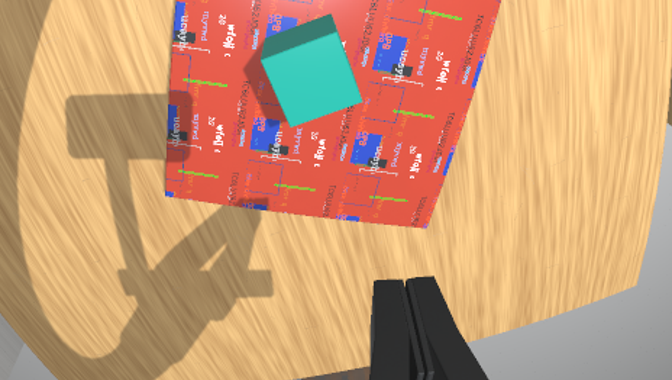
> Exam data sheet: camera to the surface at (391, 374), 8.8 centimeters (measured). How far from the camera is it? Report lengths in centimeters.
8.8 centimeters from the camera.
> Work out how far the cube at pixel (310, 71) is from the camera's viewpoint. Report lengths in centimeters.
19 centimeters from the camera.
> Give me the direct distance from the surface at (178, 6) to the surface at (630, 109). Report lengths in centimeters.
I get 27.4 centimeters.
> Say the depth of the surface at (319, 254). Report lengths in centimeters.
That's 31.4 centimeters.
